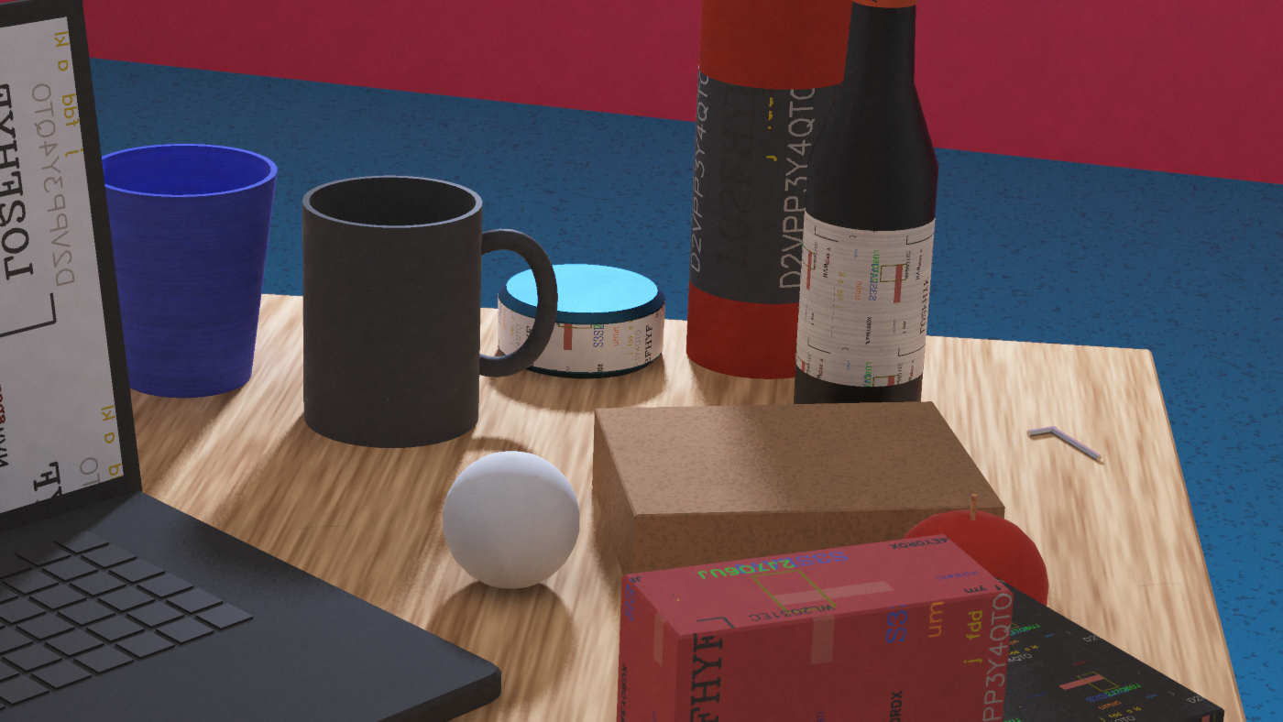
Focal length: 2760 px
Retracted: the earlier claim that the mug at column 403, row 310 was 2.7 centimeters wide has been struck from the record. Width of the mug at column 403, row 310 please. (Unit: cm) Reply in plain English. Looks like 11.9 centimetres.
